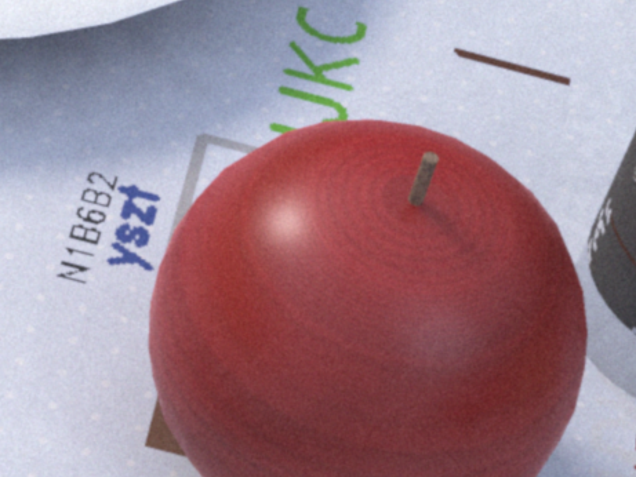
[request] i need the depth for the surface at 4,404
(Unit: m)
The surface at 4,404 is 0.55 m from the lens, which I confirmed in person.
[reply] 0.55 m from the camera.
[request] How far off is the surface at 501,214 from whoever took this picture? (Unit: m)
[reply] The depth is 0.5 m.
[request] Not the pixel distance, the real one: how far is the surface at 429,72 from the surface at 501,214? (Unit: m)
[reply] It comes to 0.167 m.
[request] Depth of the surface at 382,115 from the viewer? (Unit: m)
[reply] The depth is 0.645 m.
